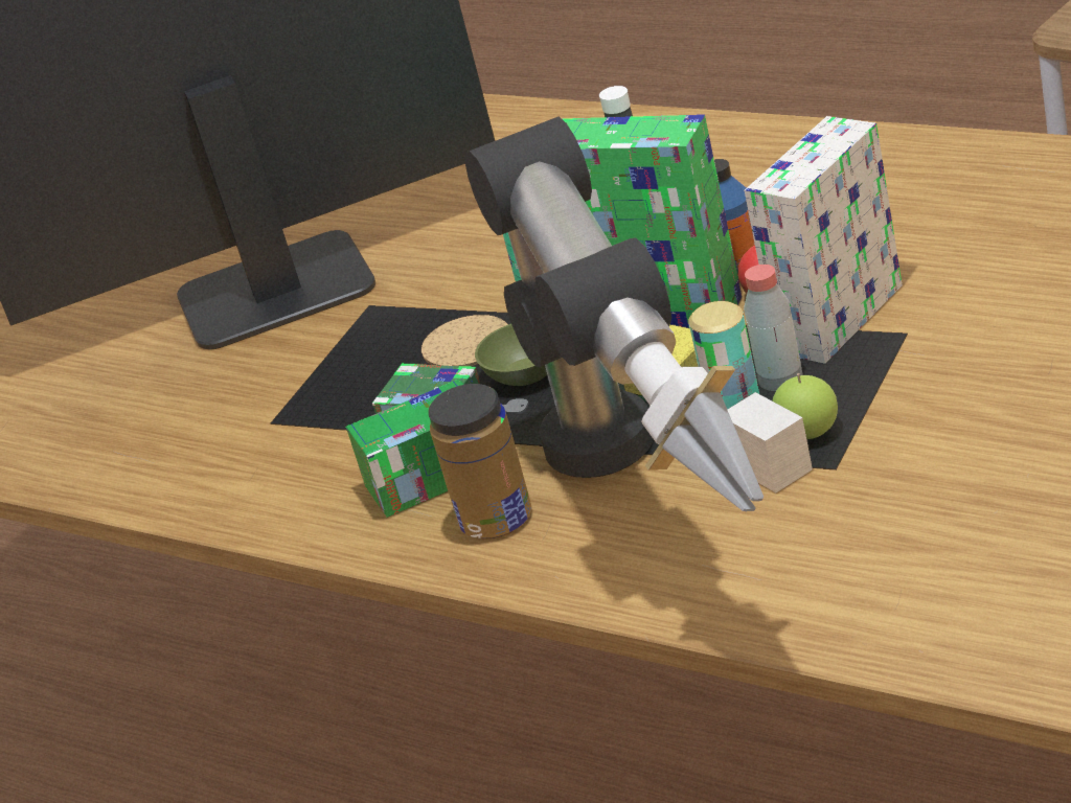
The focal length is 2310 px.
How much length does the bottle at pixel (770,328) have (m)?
0.13 m
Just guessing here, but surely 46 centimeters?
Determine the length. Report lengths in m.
0.13 m
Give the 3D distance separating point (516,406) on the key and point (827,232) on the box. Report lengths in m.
0.37 m
